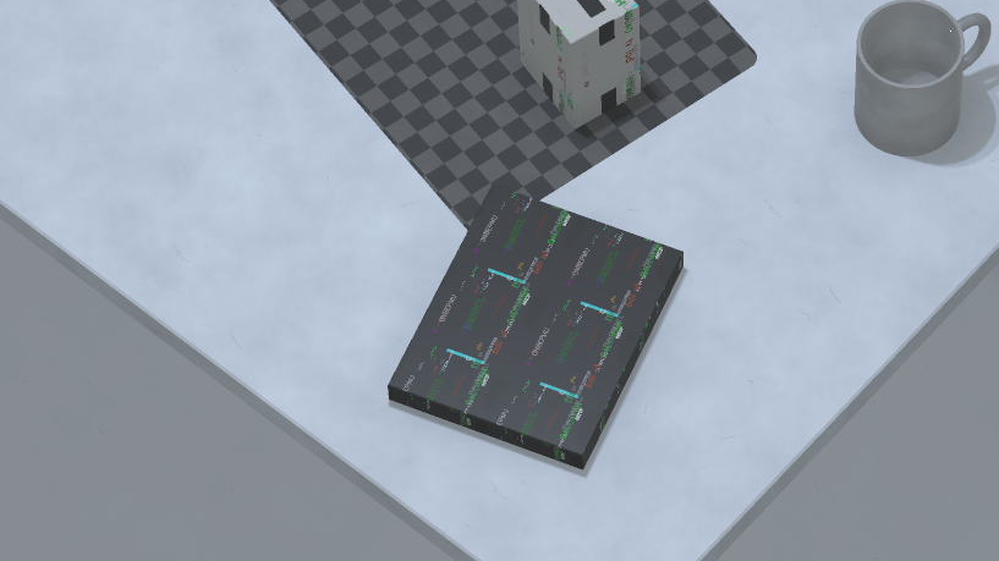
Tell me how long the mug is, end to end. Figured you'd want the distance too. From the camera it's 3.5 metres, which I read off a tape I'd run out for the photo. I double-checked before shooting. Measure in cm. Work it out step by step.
Depth ~ 350.0 cm (as stated)
Edges: (895, 155), (931, 2)
Apparent size = sqrt((931 - 895)**2 + (155 - 2)**2) = 157 px
Focal length ~ 5600 px
Physical size = depth * apparent size / focal length = 350.0 * 157 / 5600 = 9.8 cm
